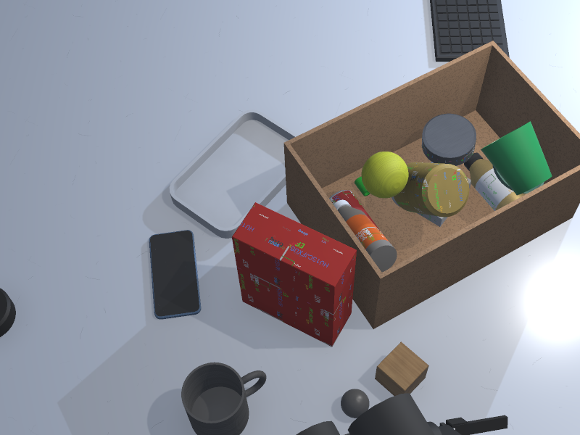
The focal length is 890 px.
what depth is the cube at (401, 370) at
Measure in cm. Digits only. 124.4
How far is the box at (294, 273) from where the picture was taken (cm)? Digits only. 117.6
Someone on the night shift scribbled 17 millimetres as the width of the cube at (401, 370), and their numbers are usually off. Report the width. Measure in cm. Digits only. 5.9
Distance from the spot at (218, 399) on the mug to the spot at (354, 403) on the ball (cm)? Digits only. 19.9
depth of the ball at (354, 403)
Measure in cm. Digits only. 123.4
